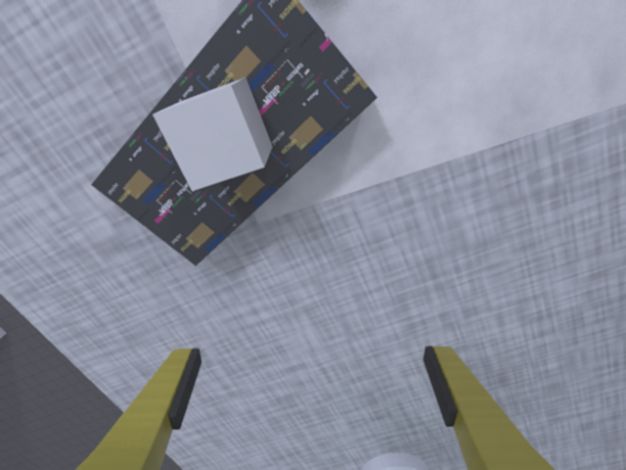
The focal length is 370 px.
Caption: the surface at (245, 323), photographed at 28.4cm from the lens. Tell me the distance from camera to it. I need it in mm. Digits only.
284
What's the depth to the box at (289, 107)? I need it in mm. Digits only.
178
